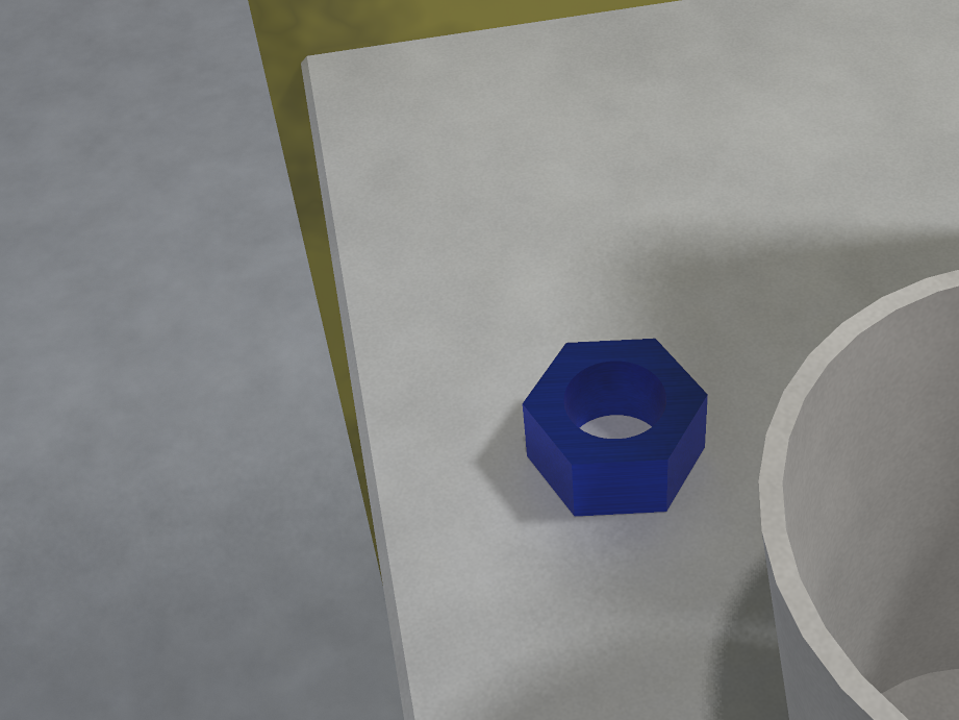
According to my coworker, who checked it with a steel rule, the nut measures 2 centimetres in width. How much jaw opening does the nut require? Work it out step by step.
Physical size ~ 2.0 cm (from the question)
So the width is 2.0 cm.
